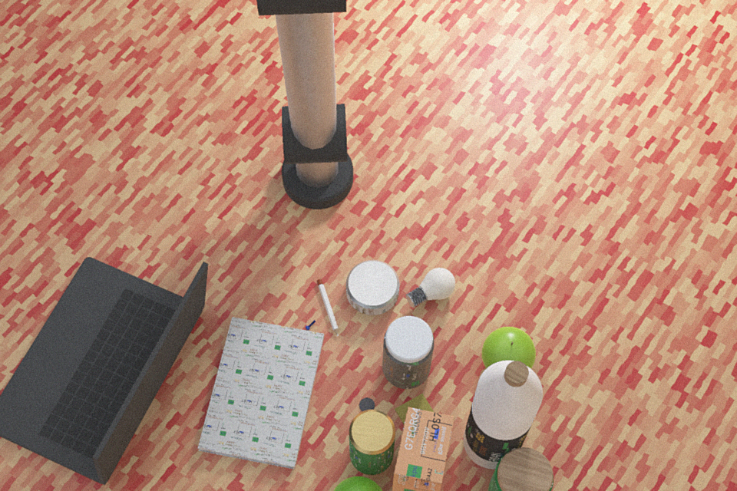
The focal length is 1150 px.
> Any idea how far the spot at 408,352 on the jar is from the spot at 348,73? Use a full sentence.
From the spot at 408,352 on the jar to the spot at 348,73 it is 0.59 meters.
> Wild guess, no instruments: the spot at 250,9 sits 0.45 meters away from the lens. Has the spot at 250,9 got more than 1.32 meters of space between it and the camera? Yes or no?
Yes
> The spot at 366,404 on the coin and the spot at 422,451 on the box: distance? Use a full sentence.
In the real scene, the spot at 366,404 on the coin and the spot at 422,451 on the box are separated by 0.22 meters, point to point.
